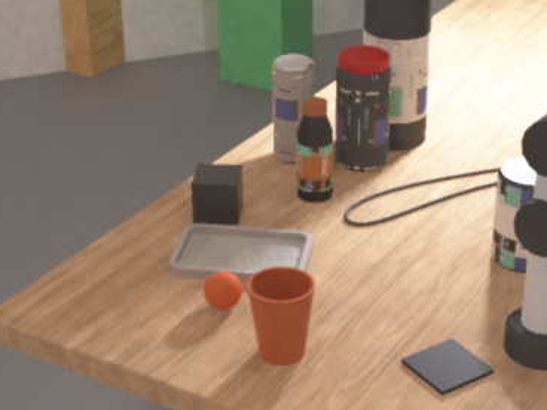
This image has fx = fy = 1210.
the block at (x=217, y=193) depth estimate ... 140 cm
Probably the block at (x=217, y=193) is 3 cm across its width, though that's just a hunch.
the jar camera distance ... 149 cm
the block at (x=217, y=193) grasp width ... 6 cm
